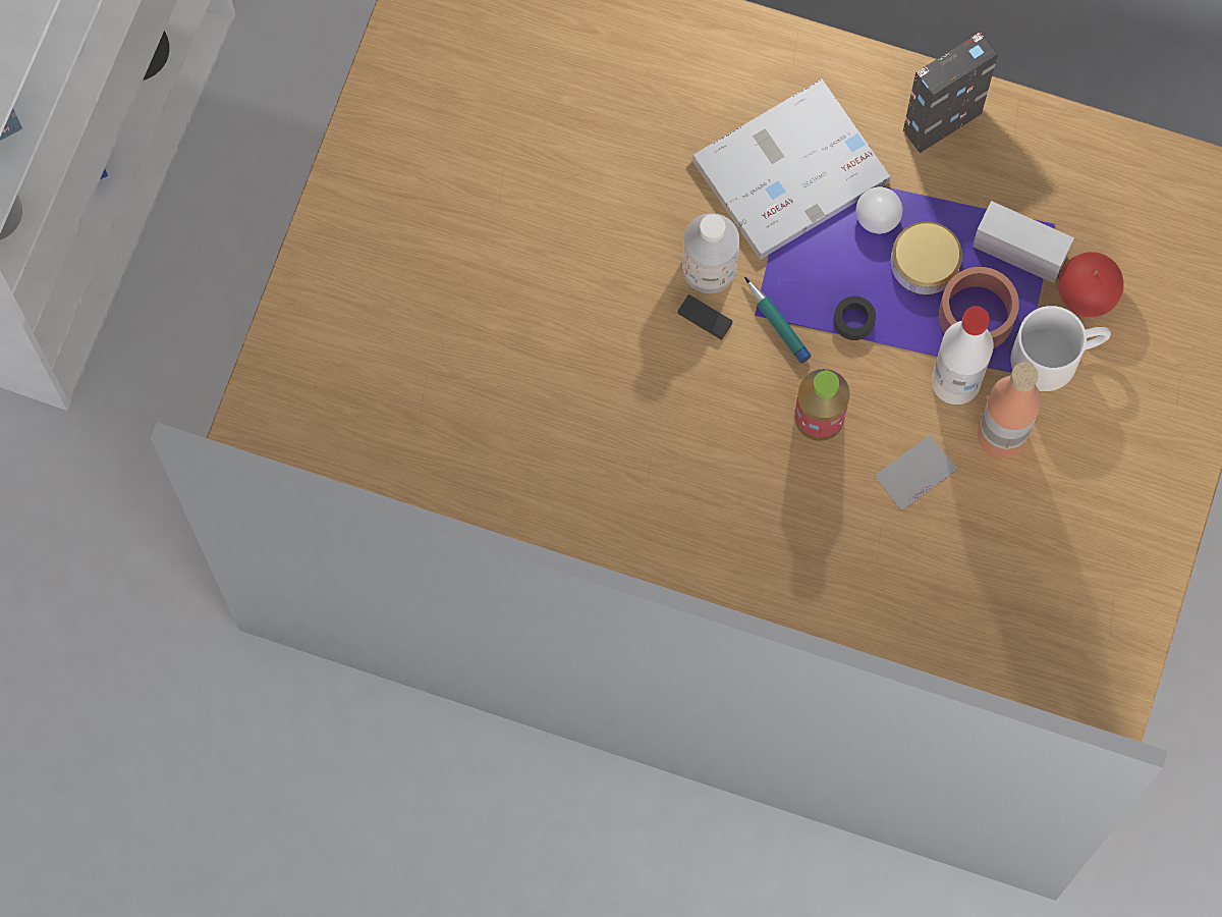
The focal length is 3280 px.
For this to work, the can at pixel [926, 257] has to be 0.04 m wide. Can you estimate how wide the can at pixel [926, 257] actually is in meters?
0.09 m.
